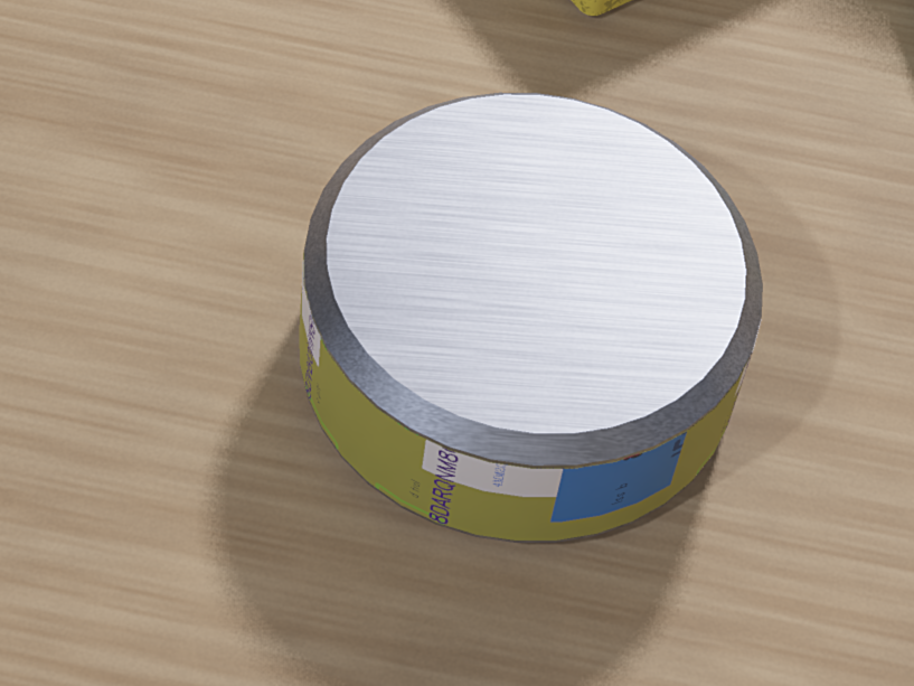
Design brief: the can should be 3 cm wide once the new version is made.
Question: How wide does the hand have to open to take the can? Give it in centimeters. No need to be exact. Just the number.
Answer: 8

